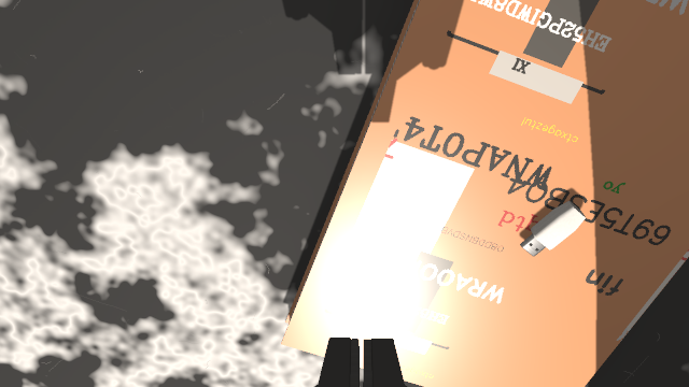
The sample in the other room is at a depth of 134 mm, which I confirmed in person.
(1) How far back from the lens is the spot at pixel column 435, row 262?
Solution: About 234 mm.
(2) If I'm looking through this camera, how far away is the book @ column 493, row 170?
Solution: About 213 mm.
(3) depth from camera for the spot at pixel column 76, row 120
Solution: About 228 mm.
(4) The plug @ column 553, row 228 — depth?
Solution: About 215 mm.
